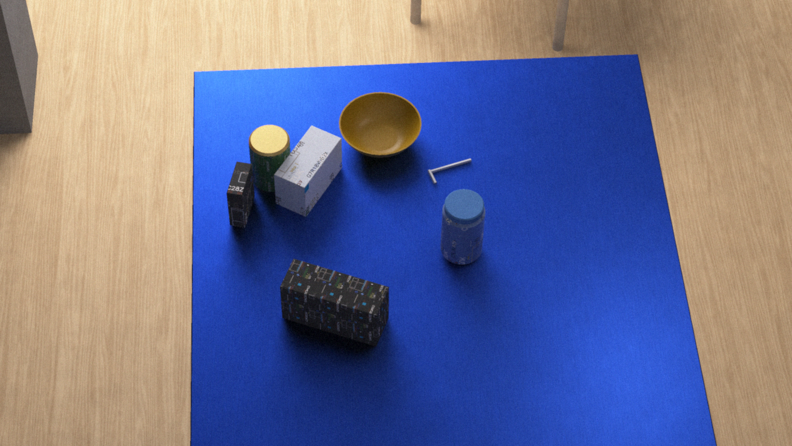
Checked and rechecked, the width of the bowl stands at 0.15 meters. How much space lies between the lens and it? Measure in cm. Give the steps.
Physical span ≈ 15.0 cm (your figure)
Edge pixels: (339, 125), (421, 125)
Span in pixels = 421 - 339 = 82 px
Focal length ≈ 1720 px
Depth = focal length * physical span / span in pixels = 1720 * 15.0 / 82 = 314.6 cm
